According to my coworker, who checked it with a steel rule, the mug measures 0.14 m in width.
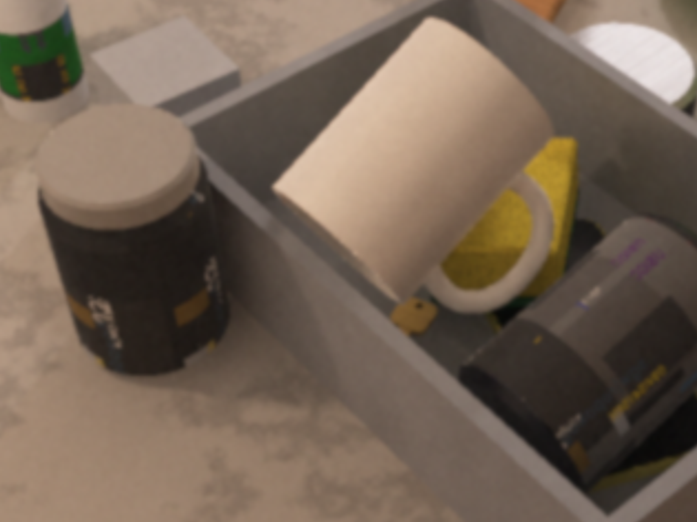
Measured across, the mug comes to 0.14 m.
